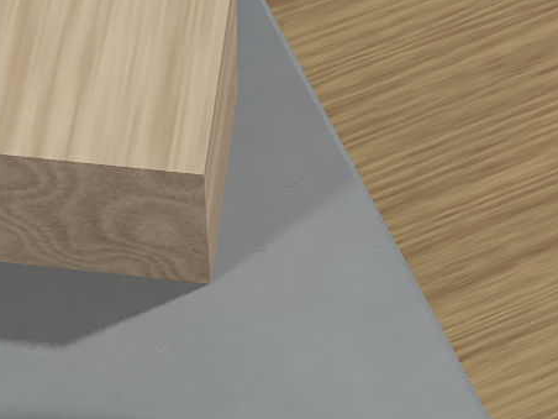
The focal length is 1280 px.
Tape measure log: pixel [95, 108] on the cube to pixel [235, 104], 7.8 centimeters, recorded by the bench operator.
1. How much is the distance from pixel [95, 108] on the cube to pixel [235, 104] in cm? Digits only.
7.8
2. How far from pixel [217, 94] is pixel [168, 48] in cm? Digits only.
1.6
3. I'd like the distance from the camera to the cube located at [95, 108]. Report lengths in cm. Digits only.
29.7
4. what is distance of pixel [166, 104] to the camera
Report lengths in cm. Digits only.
29.7
